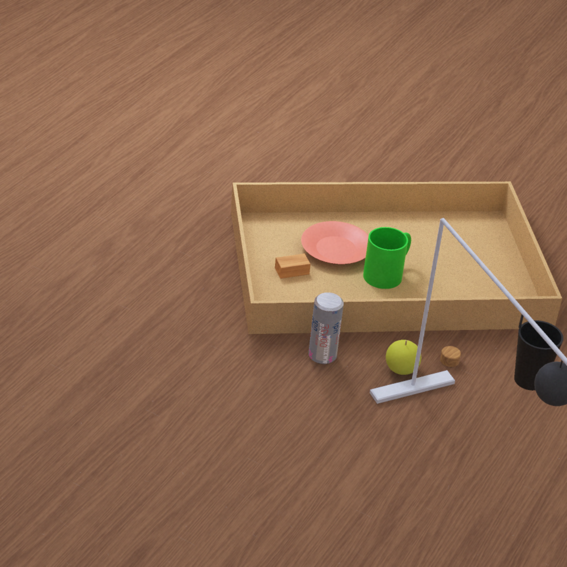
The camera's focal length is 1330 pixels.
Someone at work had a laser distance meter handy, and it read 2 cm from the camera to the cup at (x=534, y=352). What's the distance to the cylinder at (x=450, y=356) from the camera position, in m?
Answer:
2.48 m.
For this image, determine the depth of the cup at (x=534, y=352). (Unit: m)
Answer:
2 cm can't be right. It looks like about 2.01 m.
